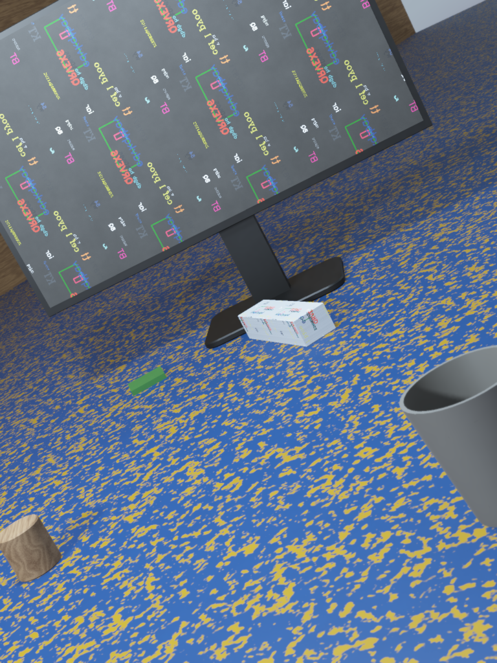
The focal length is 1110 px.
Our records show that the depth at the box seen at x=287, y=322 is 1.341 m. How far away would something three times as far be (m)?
4.023 m.
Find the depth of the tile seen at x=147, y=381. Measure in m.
1.535 m.
